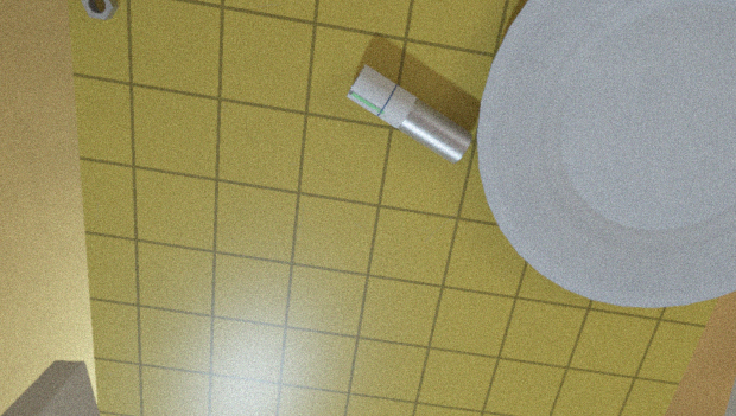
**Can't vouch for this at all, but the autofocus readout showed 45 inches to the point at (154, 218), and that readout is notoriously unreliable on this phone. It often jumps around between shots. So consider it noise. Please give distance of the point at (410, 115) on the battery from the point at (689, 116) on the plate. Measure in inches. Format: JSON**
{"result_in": 5.7}

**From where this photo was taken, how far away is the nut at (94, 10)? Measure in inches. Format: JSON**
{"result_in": 11.7}

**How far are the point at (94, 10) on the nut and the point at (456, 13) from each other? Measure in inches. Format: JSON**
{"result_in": 6.9}

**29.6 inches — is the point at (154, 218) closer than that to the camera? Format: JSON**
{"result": true}

